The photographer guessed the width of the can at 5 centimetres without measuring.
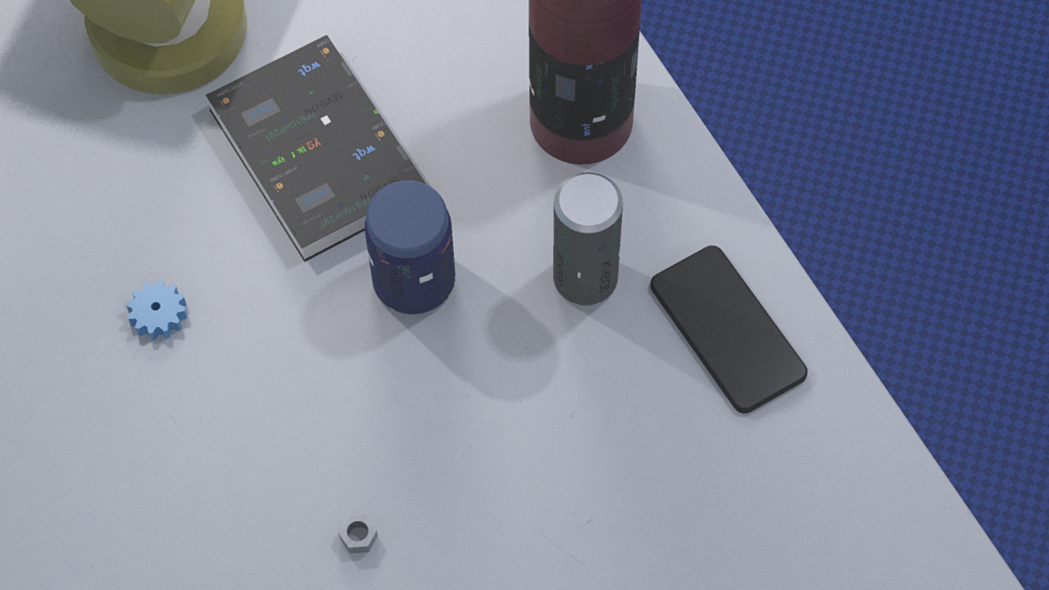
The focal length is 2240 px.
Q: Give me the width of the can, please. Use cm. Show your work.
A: Distance from the camera ≈ 173.5 cm
Edges: (553, 237), (620, 239)
Size in pixels = √((620 - 553)² + (239 - 237)²) = 67 px
Physical size = distance from the camera × size in pixels / focal length = 173.5 × 67 / 2240 = 5.2 cm
